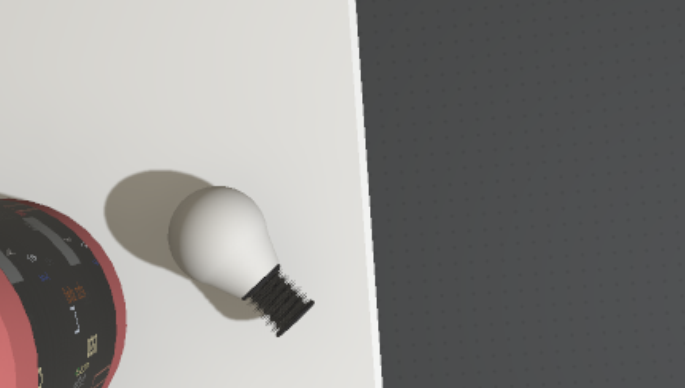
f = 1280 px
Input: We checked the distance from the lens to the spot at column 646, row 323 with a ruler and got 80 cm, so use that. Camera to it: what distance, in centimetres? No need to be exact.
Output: 80
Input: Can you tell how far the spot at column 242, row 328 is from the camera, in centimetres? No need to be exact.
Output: 25
